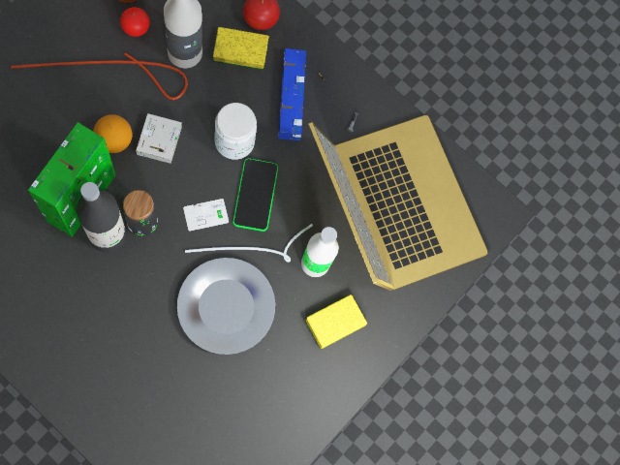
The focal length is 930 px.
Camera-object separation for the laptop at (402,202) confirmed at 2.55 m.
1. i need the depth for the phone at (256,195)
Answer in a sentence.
The camera is 2.52 m from the phone at (256,195).
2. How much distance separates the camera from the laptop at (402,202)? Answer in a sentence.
That's 2.55 m.
